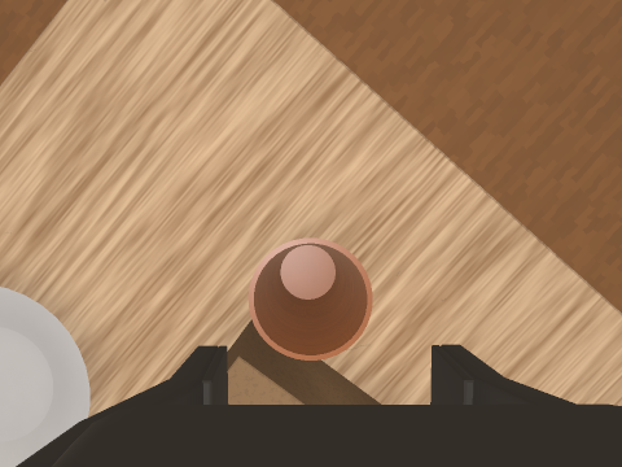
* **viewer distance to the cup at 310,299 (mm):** 332
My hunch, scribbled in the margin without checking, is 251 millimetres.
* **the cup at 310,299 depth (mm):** 332
